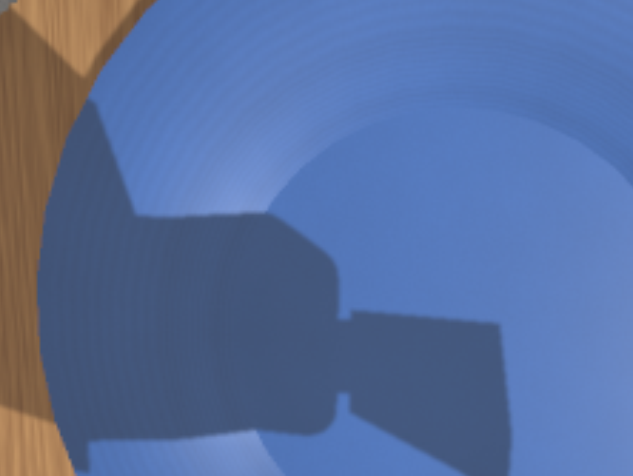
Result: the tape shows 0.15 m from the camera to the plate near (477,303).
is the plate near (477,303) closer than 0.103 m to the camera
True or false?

false

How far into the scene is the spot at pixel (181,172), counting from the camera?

0.158 m

